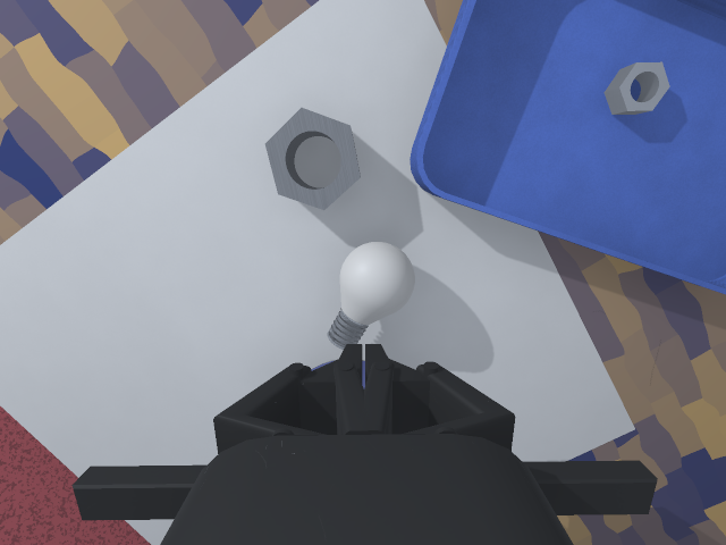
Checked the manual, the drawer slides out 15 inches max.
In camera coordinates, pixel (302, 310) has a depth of 8 inches.
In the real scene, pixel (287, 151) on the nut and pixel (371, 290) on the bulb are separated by 3 inches, point to point.
